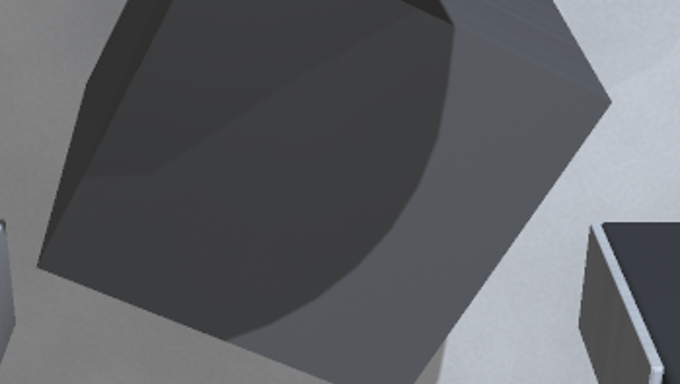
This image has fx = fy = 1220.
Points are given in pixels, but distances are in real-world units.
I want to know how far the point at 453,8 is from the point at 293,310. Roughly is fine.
4 centimetres
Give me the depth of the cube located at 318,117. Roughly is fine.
15 centimetres
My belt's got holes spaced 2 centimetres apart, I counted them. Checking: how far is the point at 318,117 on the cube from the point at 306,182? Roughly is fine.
1 centimetre
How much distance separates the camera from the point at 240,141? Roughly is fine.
15 centimetres
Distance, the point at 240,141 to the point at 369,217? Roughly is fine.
2 centimetres
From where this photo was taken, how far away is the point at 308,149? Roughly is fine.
15 centimetres
